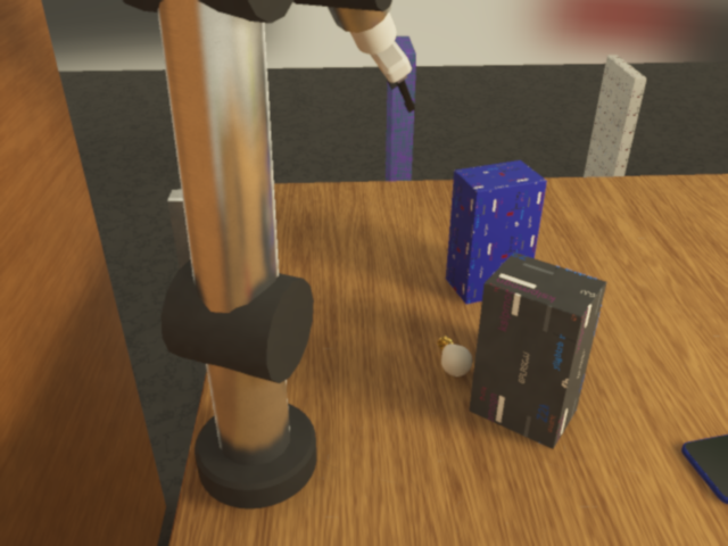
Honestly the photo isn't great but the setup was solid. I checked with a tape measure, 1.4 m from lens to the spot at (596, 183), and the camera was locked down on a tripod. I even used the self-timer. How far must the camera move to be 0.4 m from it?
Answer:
1 m
